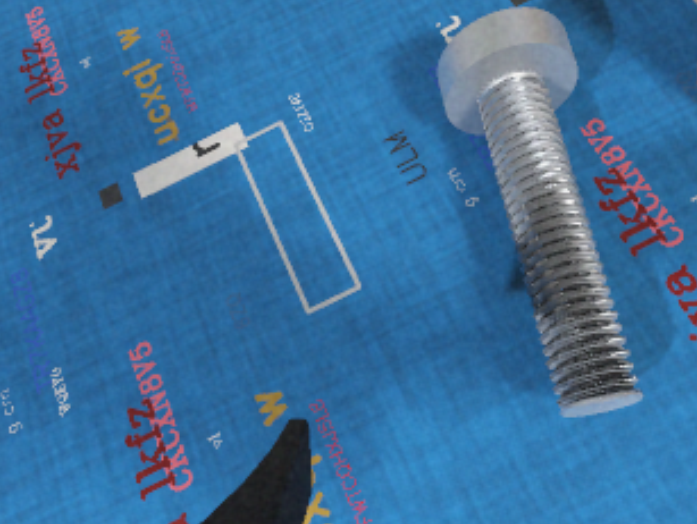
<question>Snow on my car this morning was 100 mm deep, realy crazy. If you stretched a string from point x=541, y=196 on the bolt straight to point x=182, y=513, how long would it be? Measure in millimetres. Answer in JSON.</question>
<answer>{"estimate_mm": 129}</answer>
